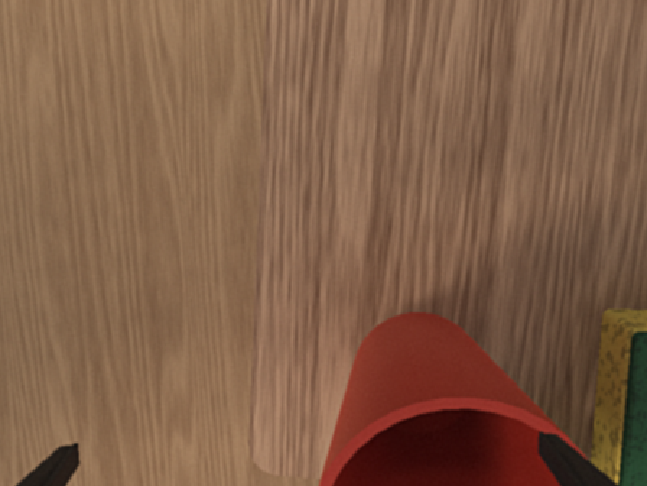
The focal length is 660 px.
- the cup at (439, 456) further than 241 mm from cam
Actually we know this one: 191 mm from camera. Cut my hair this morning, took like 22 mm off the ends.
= No.
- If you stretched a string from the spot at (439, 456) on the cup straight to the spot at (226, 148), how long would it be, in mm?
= 107
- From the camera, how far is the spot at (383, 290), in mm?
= 198
